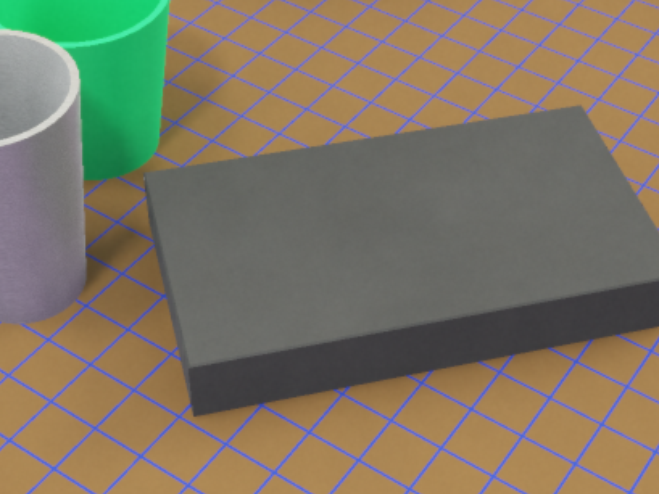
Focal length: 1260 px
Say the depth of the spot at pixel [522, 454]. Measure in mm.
461 mm
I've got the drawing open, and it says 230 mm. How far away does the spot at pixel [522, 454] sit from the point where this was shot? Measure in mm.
230 mm
